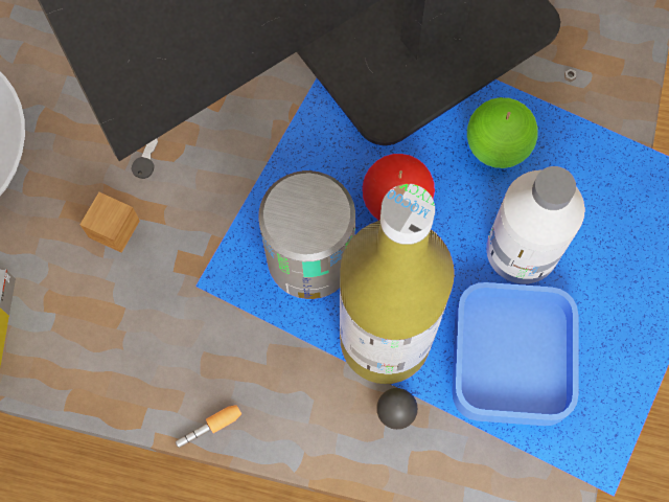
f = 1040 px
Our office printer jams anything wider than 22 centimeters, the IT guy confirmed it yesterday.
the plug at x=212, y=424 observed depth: 83.3 centimeters
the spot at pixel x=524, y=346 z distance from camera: 86.1 centimeters
